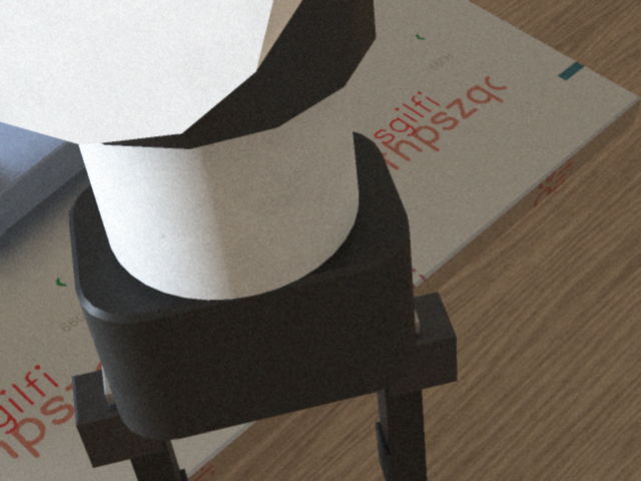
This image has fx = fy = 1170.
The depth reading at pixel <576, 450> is 1657 mm.
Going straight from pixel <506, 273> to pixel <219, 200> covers 1642 mm.
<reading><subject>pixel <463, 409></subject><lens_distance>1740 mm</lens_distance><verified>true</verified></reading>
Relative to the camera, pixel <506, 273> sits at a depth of 1917 mm.
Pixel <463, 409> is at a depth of 1740 mm.
